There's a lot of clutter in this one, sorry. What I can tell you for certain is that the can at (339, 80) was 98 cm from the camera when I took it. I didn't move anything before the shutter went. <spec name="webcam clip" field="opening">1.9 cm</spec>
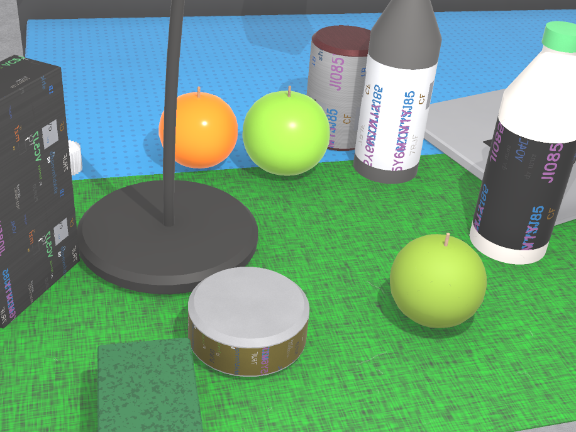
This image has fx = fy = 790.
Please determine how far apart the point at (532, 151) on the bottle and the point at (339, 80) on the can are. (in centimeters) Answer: 28.9 cm
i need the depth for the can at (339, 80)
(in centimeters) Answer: 98 cm
